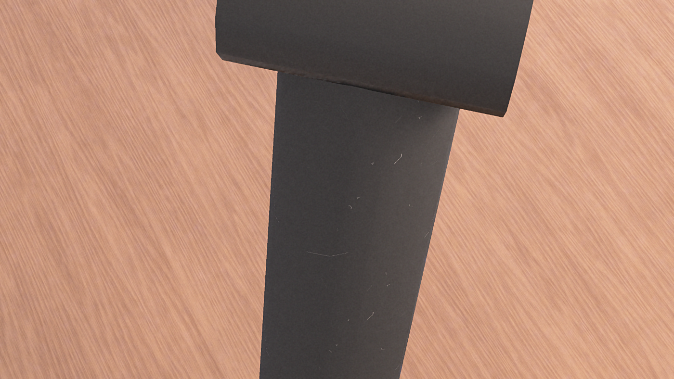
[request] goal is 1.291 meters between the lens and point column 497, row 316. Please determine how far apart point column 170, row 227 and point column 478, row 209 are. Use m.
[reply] 0.266
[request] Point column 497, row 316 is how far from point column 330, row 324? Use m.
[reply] 0.572
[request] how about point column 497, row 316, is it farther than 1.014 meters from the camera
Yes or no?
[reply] yes
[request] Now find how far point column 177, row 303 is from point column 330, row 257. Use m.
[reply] 0.604
